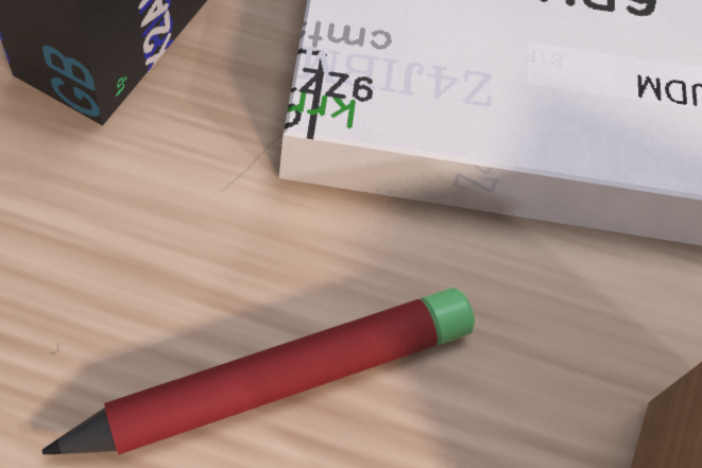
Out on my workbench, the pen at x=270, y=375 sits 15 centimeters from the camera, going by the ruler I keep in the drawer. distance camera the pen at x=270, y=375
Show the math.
Distance from the camera = 15.0 cm (from the question)
No estimate is needed, so the answer is 15.0 cm.
